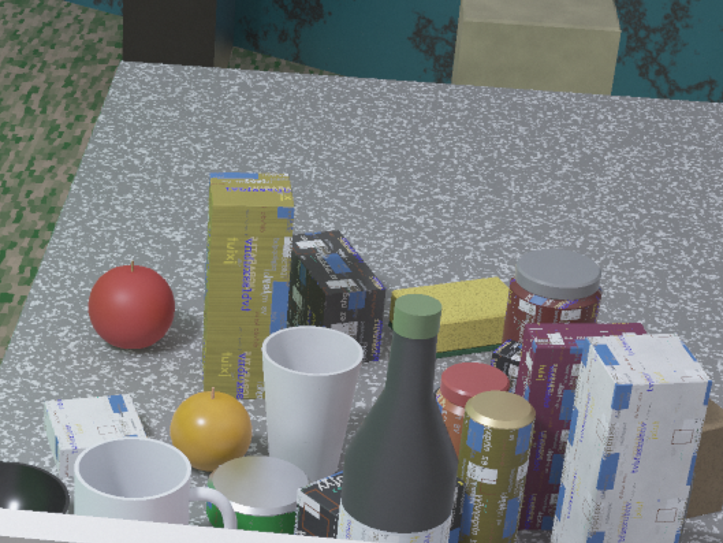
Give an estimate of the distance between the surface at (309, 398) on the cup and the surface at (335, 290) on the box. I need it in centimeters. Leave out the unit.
21
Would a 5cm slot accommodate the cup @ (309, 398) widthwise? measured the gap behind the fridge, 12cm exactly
No.
